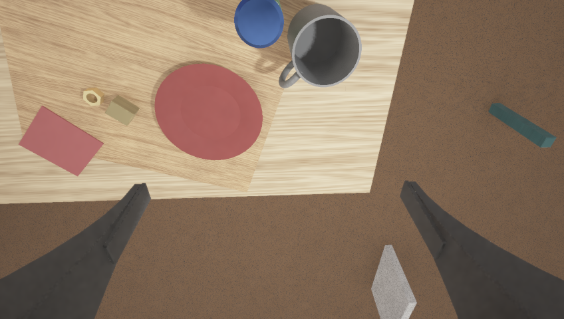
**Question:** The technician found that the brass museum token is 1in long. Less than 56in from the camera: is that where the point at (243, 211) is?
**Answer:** no

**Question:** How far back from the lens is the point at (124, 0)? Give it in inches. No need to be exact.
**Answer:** The scene depth at the point at (124, 0) is 16in.

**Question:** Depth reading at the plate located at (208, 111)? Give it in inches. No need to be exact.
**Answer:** The z-distance from the camera to the plate located at (208, 111) is 19in.

